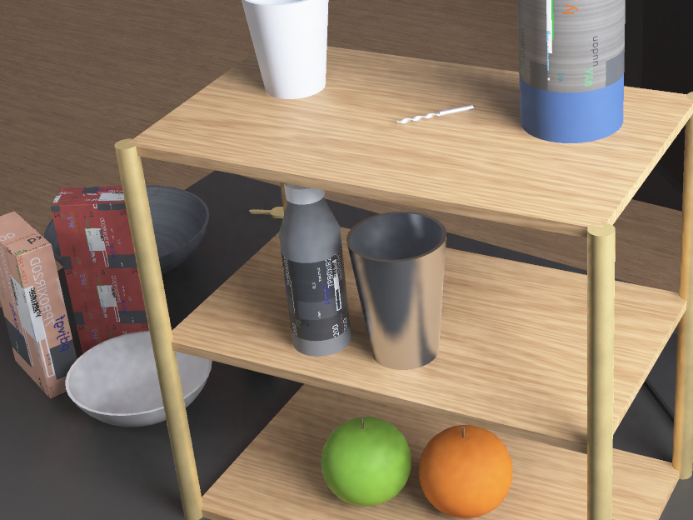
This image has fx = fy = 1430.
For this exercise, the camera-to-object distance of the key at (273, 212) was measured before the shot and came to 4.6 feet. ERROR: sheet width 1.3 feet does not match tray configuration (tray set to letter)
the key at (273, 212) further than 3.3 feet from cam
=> Yes
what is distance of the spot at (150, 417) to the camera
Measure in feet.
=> Roughly 3.6 feet
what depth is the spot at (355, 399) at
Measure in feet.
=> Roughly 3.7 feet
